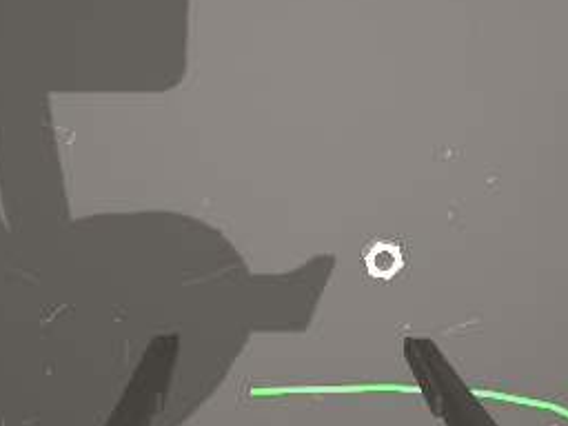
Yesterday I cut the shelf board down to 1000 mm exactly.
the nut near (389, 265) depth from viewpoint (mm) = 301
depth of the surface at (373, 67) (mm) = 281
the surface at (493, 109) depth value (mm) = 291
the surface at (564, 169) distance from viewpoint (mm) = 301
